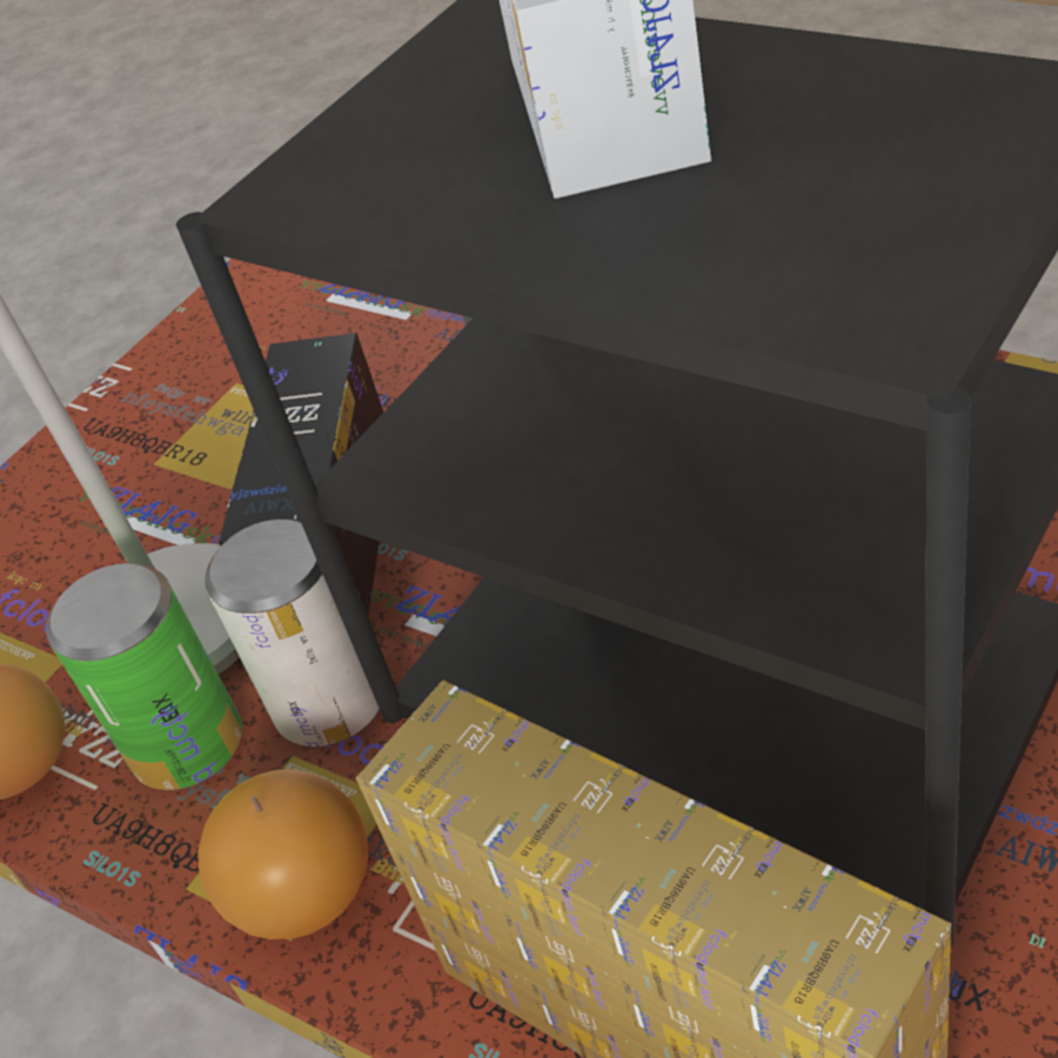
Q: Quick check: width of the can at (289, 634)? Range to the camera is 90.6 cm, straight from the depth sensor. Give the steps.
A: Depth ≈ 90.6 cm (your figure)
Opposite edges: (240, 657), (339, 615)
Span in pixels = sqrt((339 - 240)^2 + (657 - 615)^2) = 108 px
Focal length ≈ 1460 px
True span = depth * span in pixels / focal length = 90.6 * 108 / 1460 = 6.7 cm
